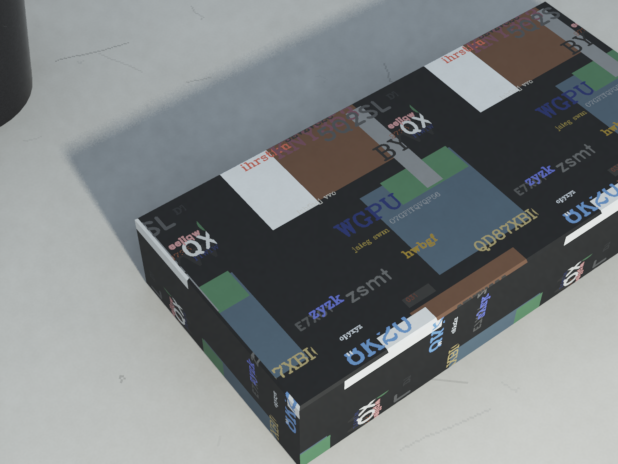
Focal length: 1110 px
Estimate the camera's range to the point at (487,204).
35.7 centimetres
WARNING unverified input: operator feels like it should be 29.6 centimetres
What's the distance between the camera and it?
35.7 centimetres
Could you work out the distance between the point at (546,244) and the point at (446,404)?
5.9 centimetres
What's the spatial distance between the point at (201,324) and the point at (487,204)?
9.9 centimetres
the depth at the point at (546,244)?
34.6 centimetres
